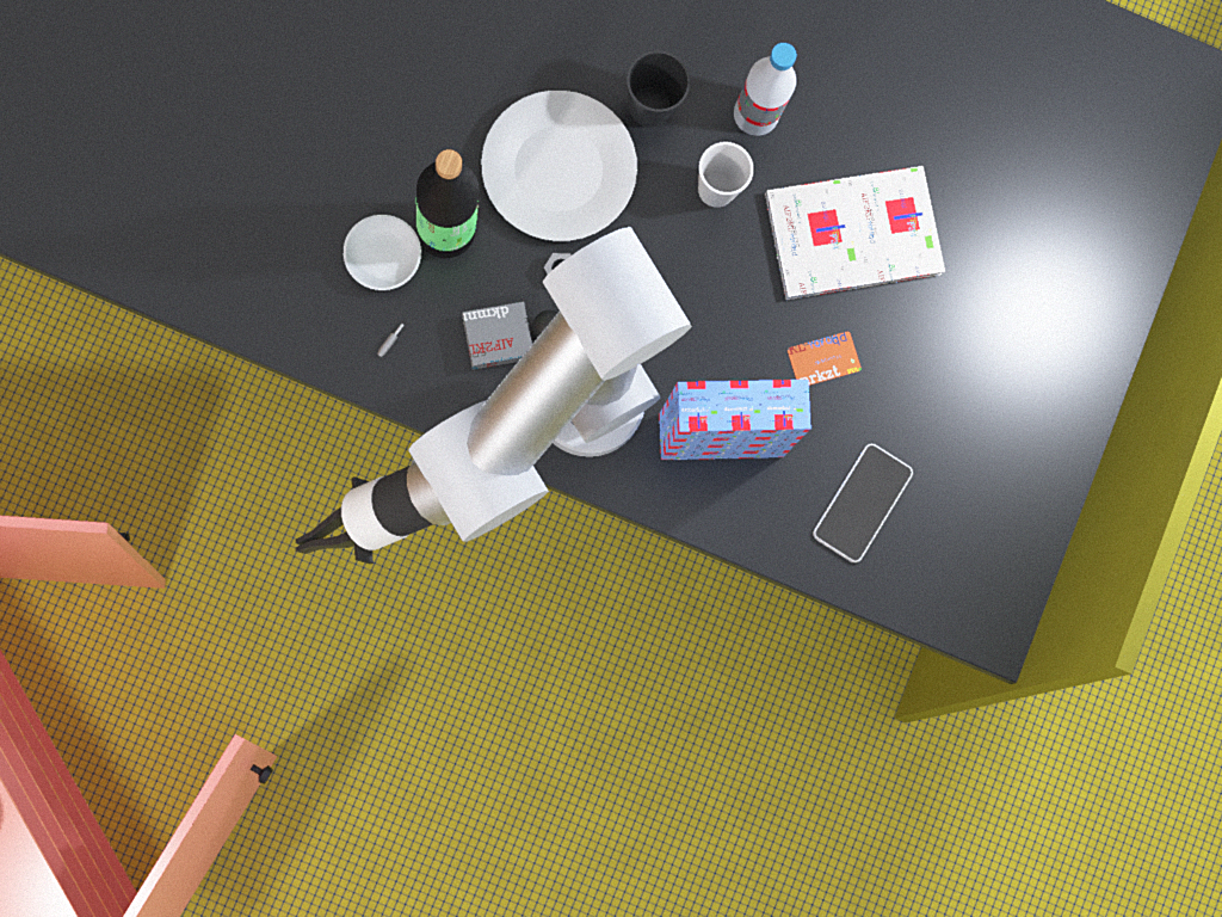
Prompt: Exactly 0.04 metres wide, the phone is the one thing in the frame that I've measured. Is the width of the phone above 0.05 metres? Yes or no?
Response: No

